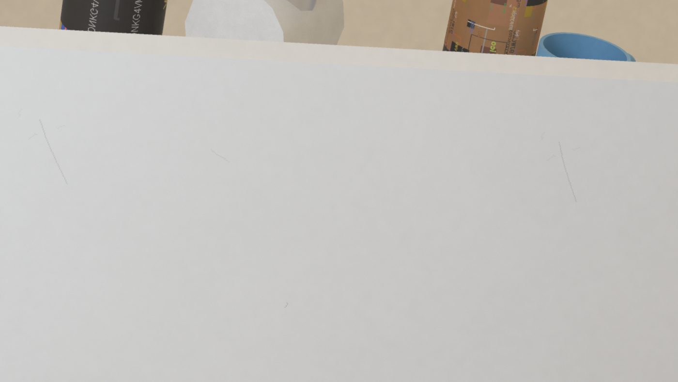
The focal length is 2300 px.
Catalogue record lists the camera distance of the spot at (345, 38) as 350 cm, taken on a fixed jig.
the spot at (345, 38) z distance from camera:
350 cm.
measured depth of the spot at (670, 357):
88 cm.
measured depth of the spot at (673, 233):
85 cm.
